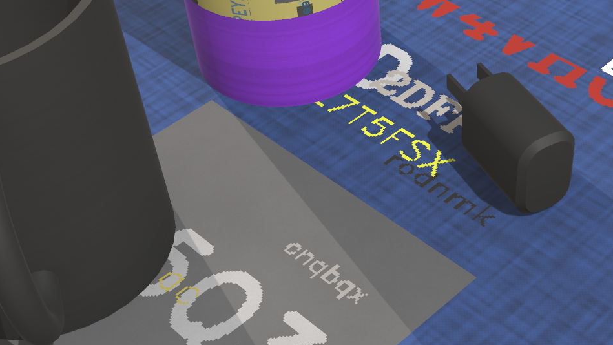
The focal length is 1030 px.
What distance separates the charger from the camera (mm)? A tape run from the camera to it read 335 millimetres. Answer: 335
